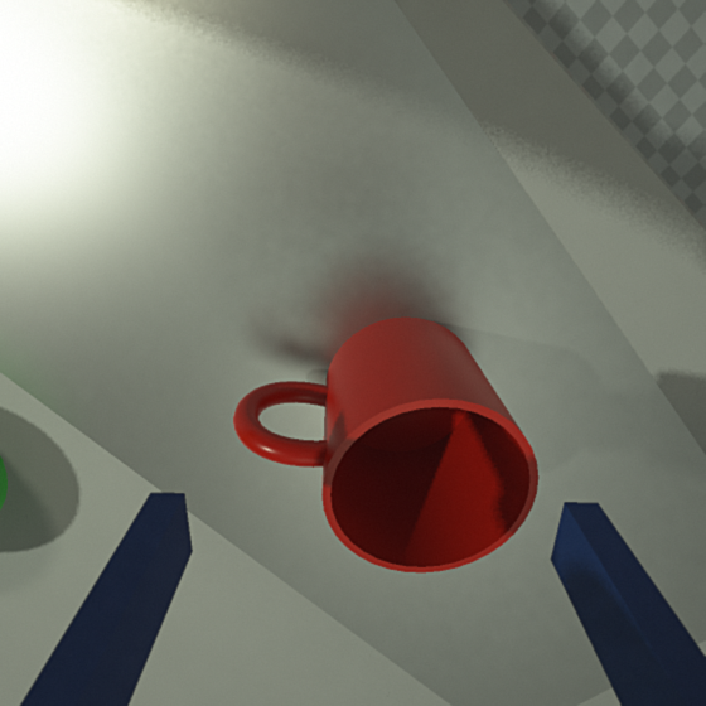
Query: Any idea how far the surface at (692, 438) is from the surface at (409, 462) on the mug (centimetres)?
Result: 15.7 cm
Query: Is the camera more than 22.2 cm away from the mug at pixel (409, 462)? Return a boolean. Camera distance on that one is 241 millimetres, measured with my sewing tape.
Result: true
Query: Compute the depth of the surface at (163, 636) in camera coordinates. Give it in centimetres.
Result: 30.6 cm
